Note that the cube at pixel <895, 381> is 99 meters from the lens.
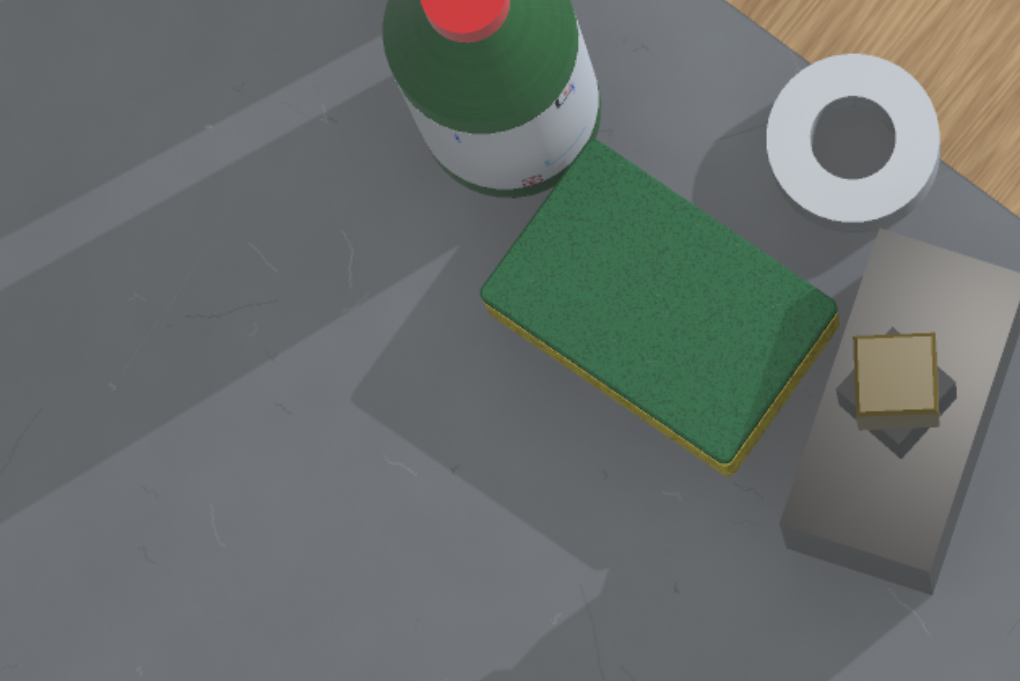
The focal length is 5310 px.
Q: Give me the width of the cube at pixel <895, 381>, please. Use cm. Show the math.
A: 99 meters can't be right, so I'll go by the picture.
Distance from the camera ≈ 185.7 cm
Edge pixels: (854, 383), (935, 379)
Span in the image = sqrt((935 - 854)^2 + (383 - 379)^2) = 81 px
Actual span = distance from the camera * span in the image / focal length = 185.7 * 81 / 5310 = 2.8 cm
